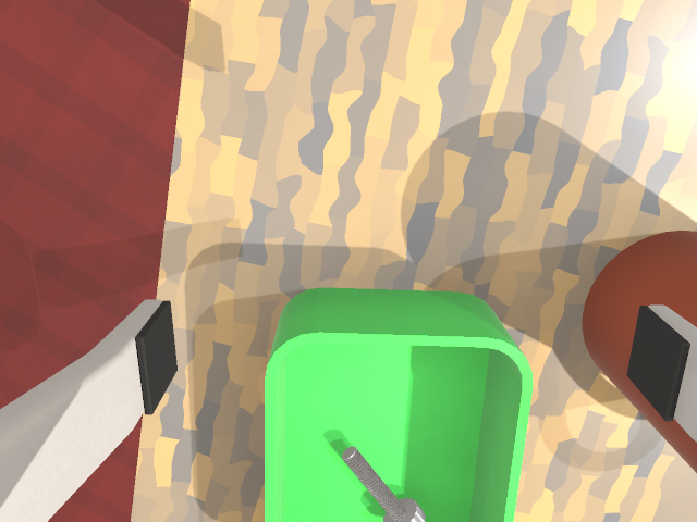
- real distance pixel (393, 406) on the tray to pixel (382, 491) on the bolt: 0.038 m
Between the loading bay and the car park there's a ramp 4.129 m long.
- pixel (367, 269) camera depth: 0.248 m
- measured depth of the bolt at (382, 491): 0.261 m
